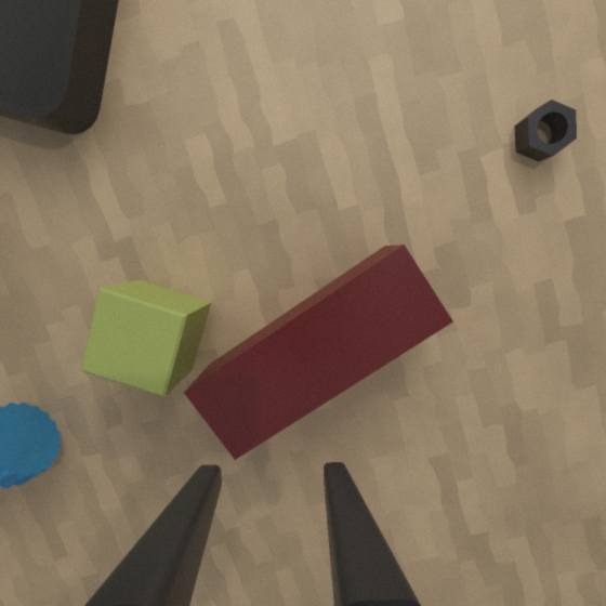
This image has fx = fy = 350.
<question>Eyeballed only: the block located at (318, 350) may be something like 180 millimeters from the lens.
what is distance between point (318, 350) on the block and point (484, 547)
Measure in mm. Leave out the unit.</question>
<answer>201</answer>
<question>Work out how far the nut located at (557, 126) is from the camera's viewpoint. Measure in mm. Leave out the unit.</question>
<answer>200</answer>
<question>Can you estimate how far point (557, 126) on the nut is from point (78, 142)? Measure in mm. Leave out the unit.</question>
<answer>281</answer>
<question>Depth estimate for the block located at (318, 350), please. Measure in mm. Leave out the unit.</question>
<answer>181</answer>
